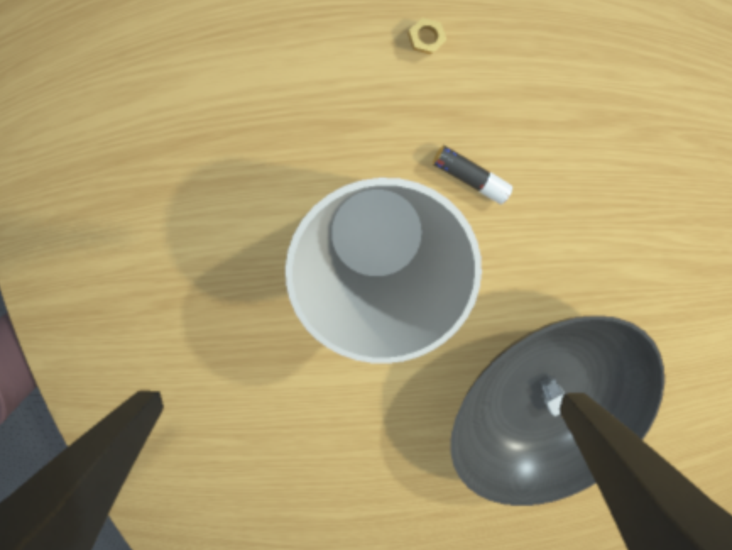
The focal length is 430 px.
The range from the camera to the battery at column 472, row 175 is 24.5cm.
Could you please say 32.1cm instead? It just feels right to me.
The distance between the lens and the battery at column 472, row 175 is 24.5cm.
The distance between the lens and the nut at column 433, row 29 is 22.3cm.
